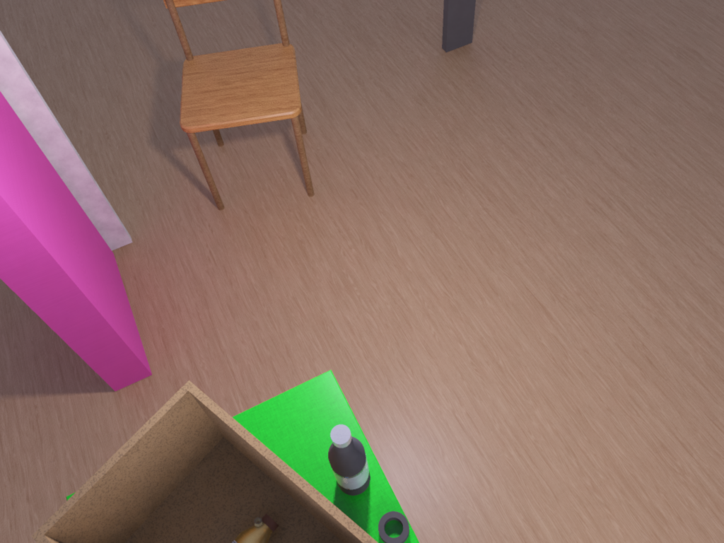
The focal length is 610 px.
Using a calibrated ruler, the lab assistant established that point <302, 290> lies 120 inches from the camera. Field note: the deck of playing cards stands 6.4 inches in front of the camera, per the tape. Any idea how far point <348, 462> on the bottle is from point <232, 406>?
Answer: Approximately 62.3 inches.
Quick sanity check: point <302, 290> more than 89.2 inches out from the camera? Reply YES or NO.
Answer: YES.
